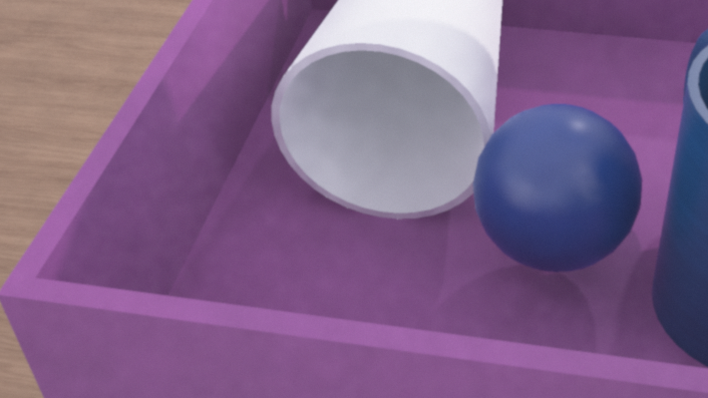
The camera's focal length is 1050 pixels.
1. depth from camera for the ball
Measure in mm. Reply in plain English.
The ball is at a depth of 326 mm.
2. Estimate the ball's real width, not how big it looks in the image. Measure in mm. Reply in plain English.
The width of the ball is 54 mm.
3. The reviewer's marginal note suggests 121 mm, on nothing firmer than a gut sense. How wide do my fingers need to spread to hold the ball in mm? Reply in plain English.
Width-wise, the ball comes in at 54 mm.
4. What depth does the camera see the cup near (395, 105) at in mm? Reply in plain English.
The camera sees the cup near (395, 105) at a depth of 435 mm.
